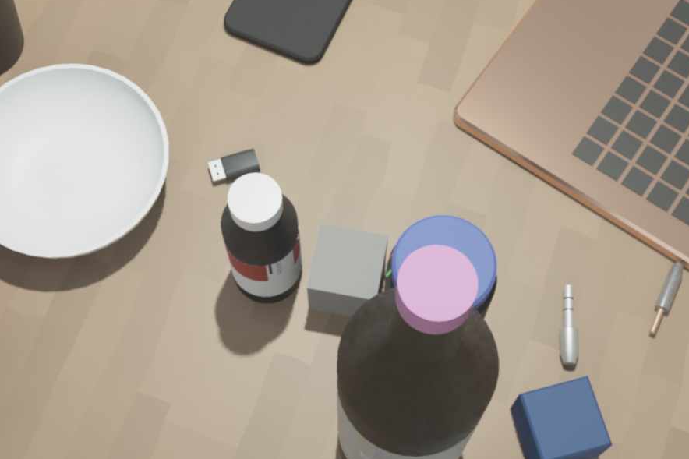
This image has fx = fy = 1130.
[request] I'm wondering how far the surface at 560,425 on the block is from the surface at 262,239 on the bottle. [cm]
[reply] 20.5 centimetres.
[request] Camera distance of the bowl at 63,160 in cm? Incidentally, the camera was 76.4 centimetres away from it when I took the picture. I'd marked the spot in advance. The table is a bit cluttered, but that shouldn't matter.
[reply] 76.4 centimetres.
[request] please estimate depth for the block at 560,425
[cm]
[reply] 66 centimetres.
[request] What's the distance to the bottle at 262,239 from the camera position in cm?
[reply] 64.1 centimetres.
